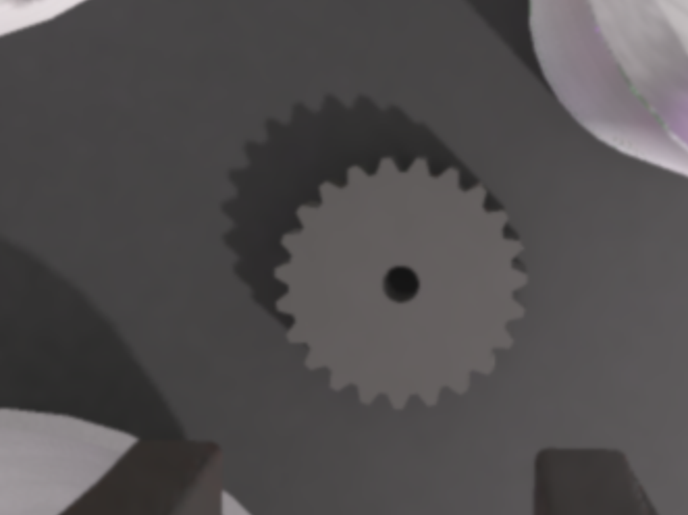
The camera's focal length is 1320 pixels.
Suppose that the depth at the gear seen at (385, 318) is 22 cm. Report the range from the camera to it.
22 cm
